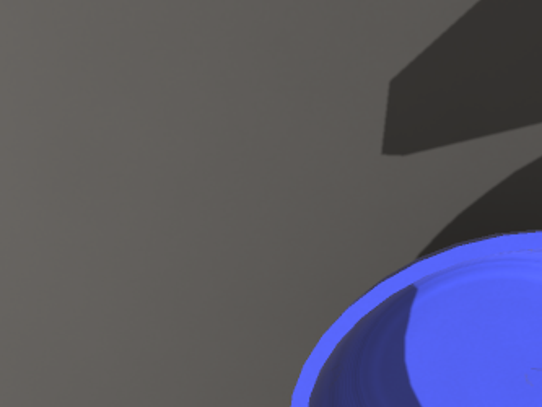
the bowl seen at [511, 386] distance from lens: 6.4 inches
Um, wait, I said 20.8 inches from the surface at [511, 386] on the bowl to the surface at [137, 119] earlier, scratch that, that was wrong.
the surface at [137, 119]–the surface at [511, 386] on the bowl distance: 3.5 inches
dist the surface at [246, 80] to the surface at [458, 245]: 1.7 inches
